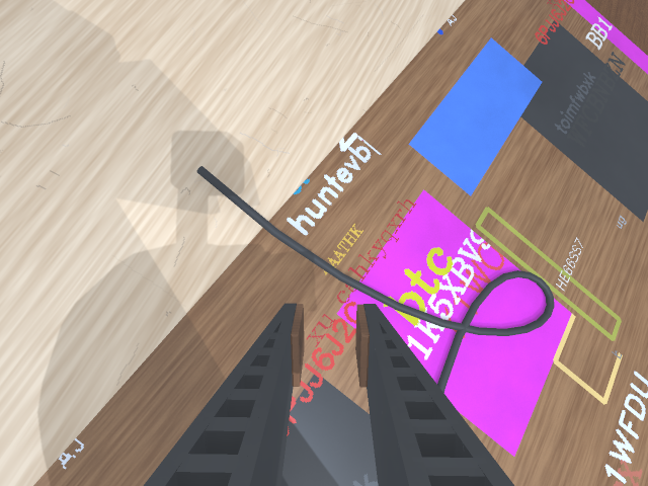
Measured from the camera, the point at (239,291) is 19.6 cm away.
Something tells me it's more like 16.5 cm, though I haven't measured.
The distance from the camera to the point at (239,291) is 19.6 cm.
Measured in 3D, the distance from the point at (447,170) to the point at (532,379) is 14.8 cm.
